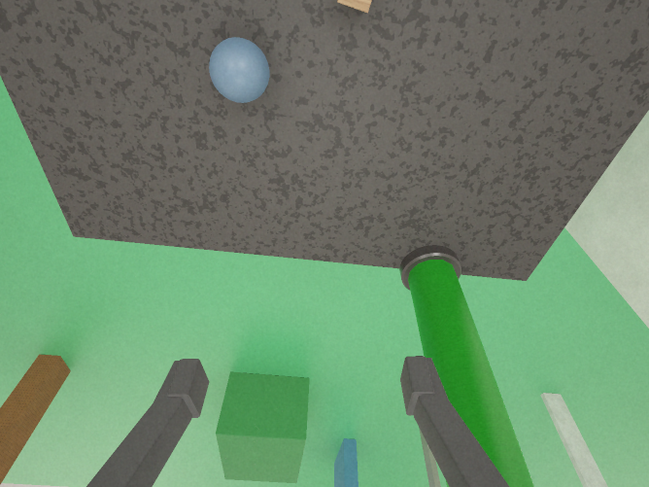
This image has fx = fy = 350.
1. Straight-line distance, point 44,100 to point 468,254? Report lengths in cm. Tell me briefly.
The distance from point 44,100 to point 468,254 is 57.3 centimetres.
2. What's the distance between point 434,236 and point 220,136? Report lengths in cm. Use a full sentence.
Measured in 3D, the distance from point 434,236 to point 220,136 is 31.9 centimetres.
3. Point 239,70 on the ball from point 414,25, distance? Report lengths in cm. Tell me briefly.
Straight-line distance, point 239,70 on the ball to point 414,25: 17.3 centimetres.
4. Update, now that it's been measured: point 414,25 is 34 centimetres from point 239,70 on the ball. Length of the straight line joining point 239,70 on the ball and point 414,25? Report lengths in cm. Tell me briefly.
Point 239,70 on the ball and point 414,25 are 34 centimetres apart.
